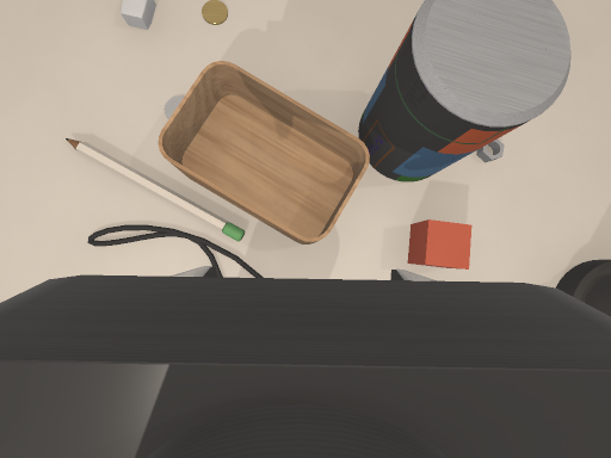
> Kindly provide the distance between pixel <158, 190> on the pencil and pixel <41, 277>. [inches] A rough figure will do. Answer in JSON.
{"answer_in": 4}
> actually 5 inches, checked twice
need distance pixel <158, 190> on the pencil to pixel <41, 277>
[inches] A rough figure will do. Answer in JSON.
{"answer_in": 5}
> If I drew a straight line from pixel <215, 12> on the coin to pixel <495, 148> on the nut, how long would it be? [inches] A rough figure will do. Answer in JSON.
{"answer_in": 12}
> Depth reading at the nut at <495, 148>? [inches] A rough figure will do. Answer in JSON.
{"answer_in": 12}
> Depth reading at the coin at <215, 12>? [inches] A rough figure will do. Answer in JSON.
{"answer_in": 12}
